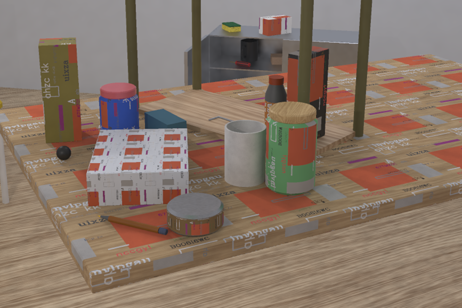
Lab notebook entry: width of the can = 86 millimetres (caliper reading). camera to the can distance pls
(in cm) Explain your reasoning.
Actual size = 8.6 cm (given)
Edges: (167, 215), (223, 215)
Apparent size = 223 - 167 = 56 px
Focal length ~ 700 px
Depth = focal length * actual size / apparent size = 700 * 8.6 / 56 = 107.5 cm
